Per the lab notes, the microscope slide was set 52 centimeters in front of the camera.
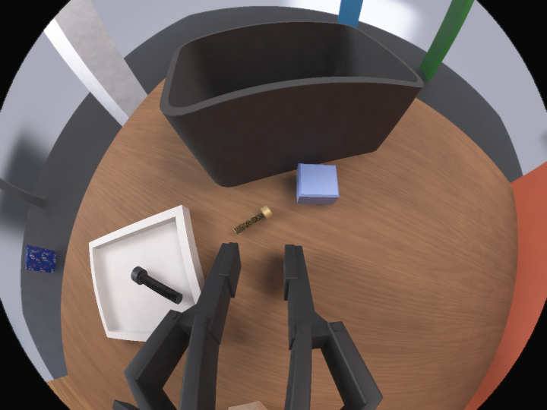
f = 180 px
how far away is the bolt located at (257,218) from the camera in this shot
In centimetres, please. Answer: 14
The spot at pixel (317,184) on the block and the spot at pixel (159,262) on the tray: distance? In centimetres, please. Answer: 15
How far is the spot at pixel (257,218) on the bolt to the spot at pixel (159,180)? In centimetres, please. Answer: 11
